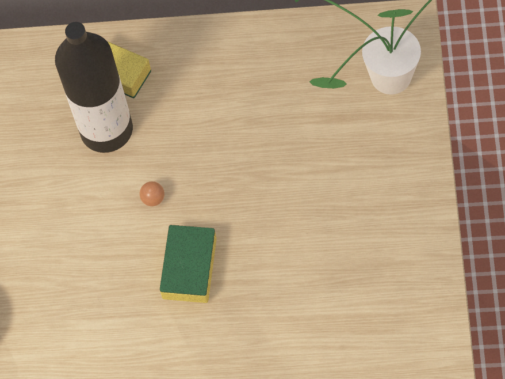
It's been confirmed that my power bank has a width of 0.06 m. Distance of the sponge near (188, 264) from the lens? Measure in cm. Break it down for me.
Physical size ≈ 7.4 cm
Opposite edges: (164, 260), (212, 266)
Apparent size = √((212 − 164)² + (266 − 260)²) = 48 px
Focal length ≈ 1630 px
Distance from the camera = focal length × physical size ÷ apparent size = 1630 × 7.4 ÷ 48 = 251.3 cm
